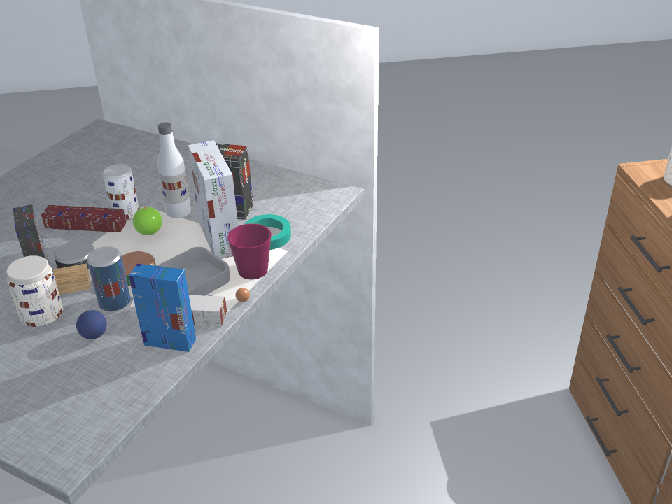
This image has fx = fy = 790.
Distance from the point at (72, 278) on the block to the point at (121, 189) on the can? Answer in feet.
0.9 feet
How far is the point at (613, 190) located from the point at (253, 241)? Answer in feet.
3.5 feet
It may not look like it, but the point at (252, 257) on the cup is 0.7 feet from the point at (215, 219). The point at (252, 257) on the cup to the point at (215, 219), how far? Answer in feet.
0.7 feet
